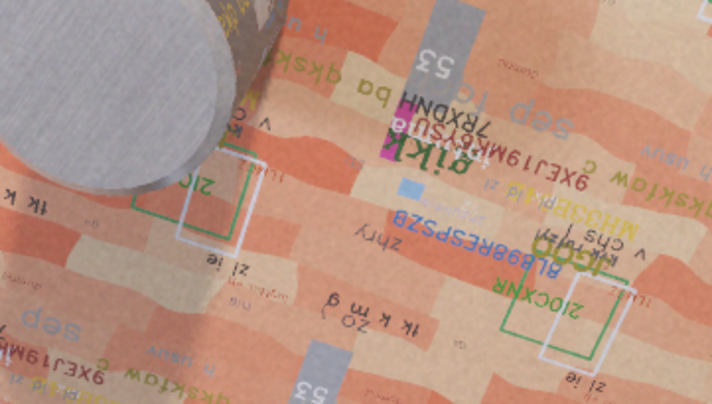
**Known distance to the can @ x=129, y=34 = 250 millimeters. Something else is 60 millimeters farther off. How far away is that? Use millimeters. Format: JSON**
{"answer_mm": 310}

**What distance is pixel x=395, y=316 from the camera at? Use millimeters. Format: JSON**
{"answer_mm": 366}

